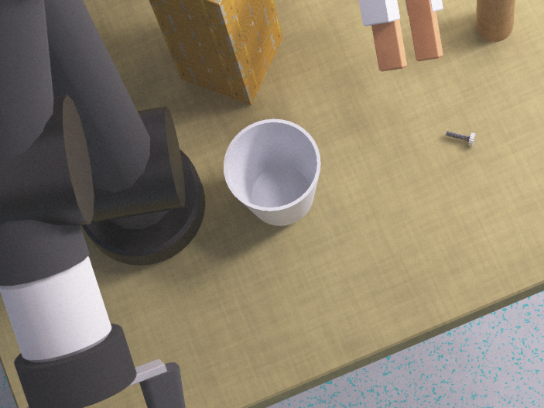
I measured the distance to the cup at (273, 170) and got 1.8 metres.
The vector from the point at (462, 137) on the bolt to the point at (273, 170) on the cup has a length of 0.2 metres.
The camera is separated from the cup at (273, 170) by 1.8 metres.
